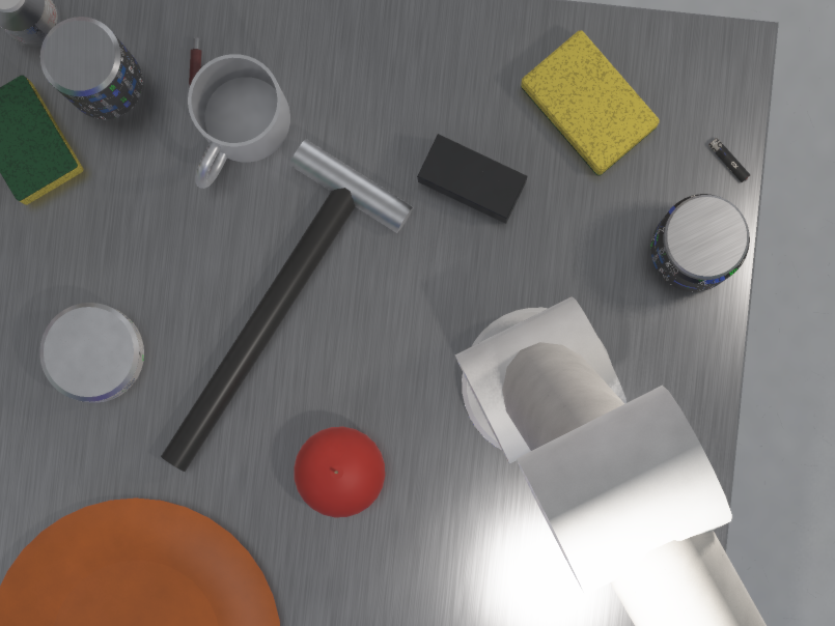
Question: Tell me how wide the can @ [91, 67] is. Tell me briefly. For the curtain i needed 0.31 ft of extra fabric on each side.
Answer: The can @ [91, 67]: about 0.2 ft.

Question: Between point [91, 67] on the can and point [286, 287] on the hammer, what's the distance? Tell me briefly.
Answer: Approximately 0.8 ft.

